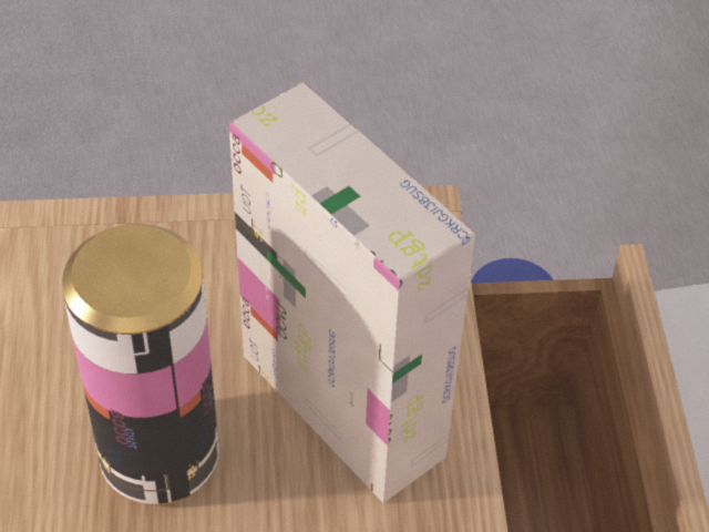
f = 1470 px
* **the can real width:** 5.2 centimetres
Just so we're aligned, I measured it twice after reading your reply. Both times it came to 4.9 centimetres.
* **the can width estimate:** 4.9 centimetres
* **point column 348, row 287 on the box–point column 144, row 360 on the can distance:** 7.7 centimetres
